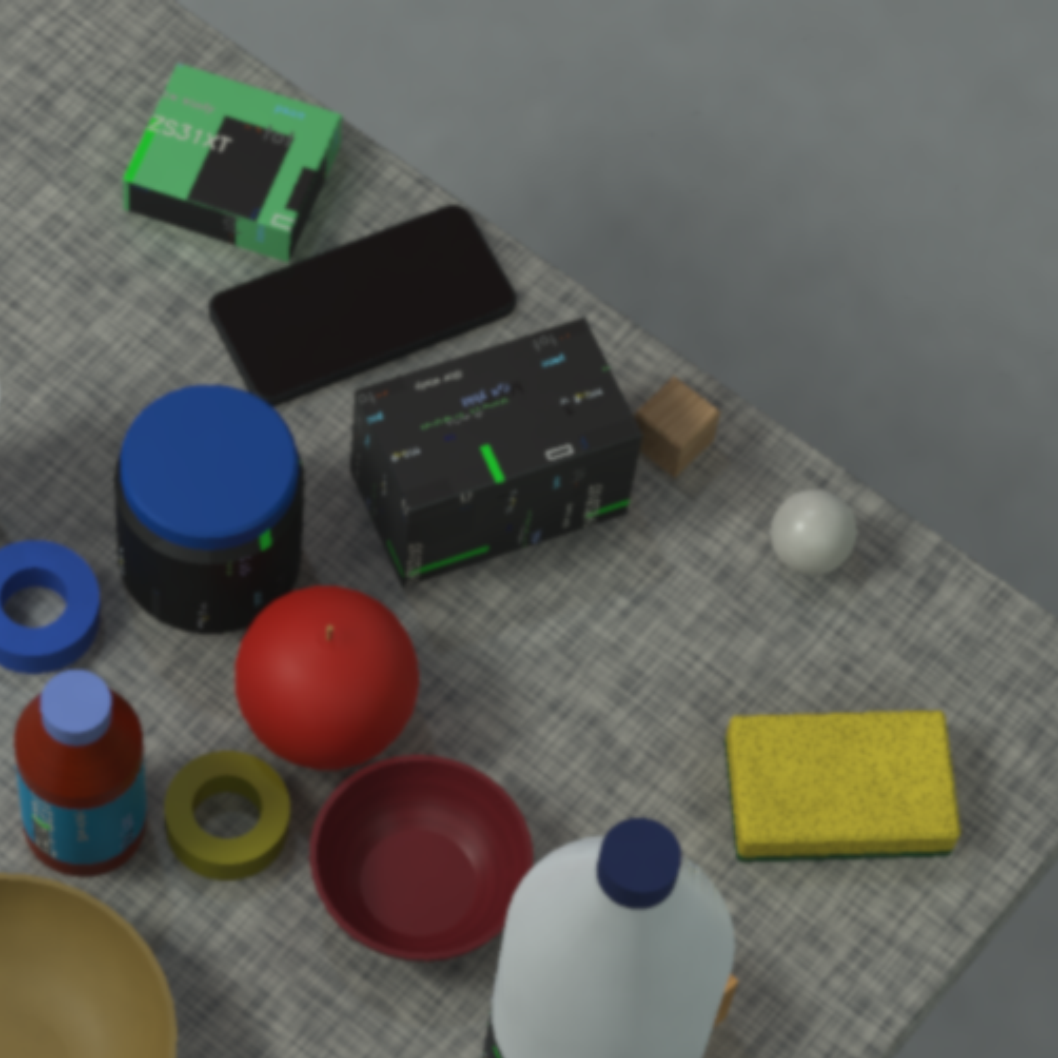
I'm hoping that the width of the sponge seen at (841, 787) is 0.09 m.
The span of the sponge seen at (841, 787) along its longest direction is 0.1 m.
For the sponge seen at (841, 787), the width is 0.07 m.
